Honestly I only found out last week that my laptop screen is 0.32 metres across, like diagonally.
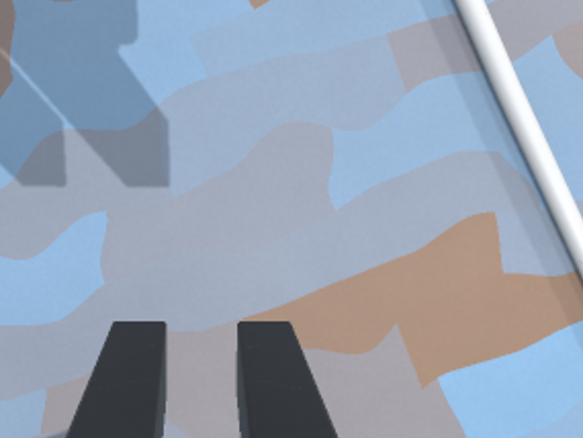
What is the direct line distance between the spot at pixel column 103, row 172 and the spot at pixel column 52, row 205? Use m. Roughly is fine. Around 0.01 metres.
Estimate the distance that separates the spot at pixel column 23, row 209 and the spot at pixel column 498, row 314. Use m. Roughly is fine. Around 0.09 metres.
